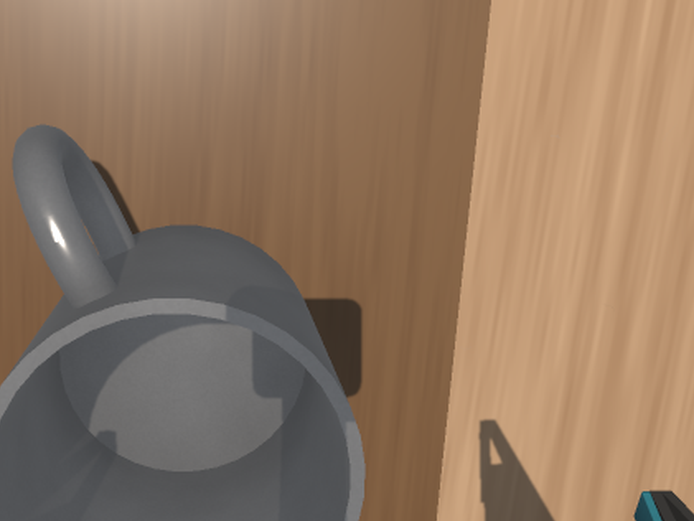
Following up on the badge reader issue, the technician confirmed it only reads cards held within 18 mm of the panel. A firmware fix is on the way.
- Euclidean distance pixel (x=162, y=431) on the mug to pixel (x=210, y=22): 119 mm.
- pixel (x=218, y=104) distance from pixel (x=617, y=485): 176 mm.
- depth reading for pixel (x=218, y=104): 249 mm.
